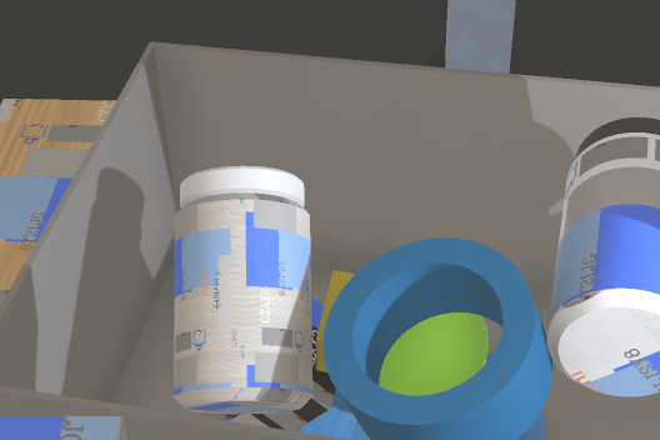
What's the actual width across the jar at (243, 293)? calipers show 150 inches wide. It looks closer to 3 inches, so I'd double-check that 150 inches.
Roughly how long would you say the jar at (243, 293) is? 5 inches
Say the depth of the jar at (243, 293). 26 inches
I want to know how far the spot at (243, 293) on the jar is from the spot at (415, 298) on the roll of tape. 4 inches
